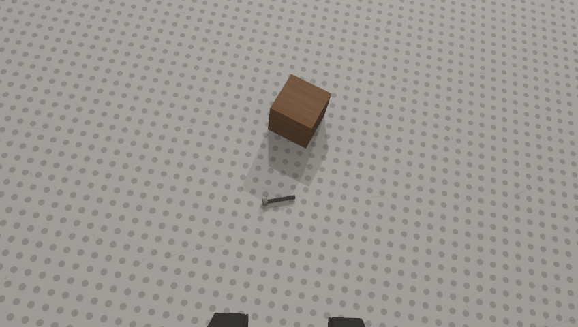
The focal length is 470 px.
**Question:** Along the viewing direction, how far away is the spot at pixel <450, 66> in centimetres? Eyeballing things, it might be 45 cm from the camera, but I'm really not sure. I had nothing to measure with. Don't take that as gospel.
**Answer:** 36.4

